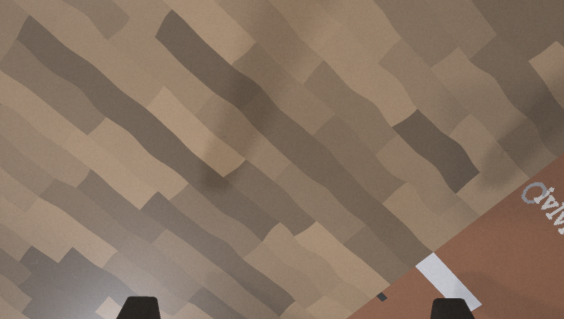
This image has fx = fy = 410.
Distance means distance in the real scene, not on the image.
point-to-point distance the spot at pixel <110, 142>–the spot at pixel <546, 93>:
12.3 centimeters
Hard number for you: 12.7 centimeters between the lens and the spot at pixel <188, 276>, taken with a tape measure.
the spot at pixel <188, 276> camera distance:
12.7 centimeters
